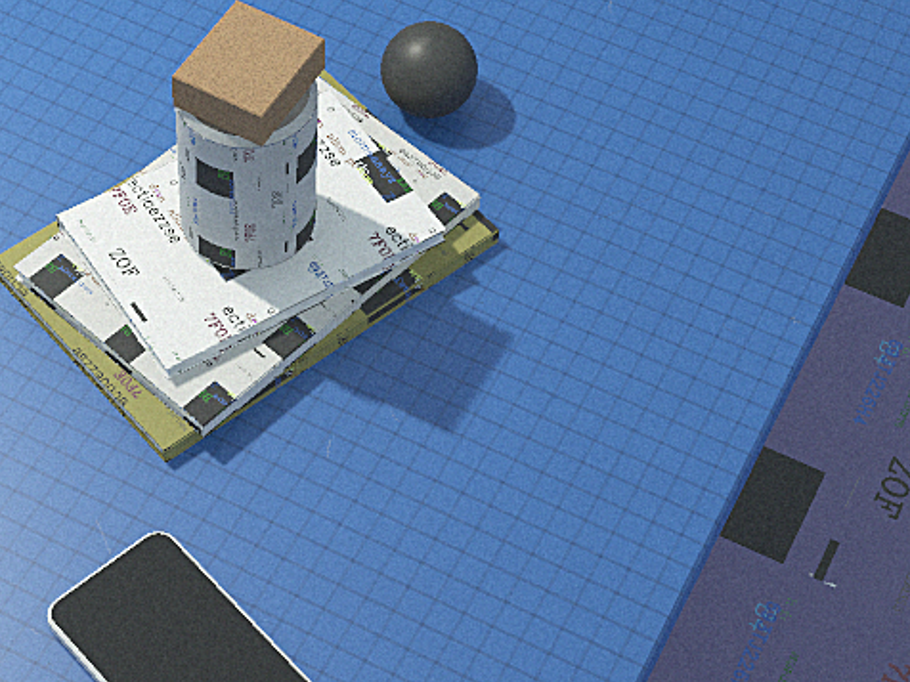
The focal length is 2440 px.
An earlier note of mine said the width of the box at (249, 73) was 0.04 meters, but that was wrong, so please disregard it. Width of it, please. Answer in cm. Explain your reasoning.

Depth ≈ 123.6 cm
Endpoints: (205, 37), (292, 106)
Span in pixels = √((292 - 205)² + (106 - 37)²) = 111 px
Physical span = depth · span in pixels / focal length = 123.6 · 111 / 2440 = 5.6 cm
